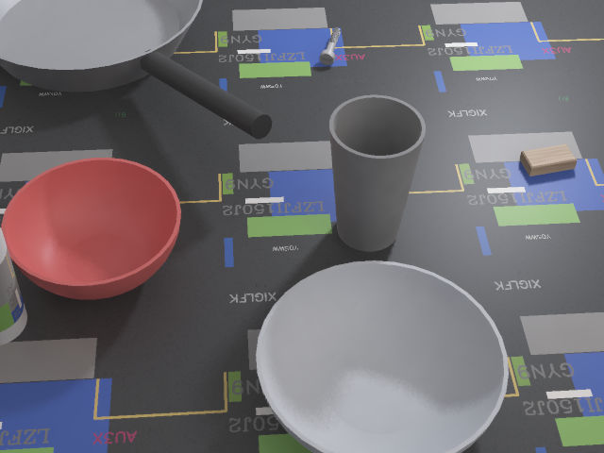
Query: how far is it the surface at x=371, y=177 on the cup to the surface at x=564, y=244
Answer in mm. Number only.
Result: 192
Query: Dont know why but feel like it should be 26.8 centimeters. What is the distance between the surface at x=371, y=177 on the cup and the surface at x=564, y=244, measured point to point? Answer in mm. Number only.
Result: 192
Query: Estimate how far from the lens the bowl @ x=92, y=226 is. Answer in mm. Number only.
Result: 815
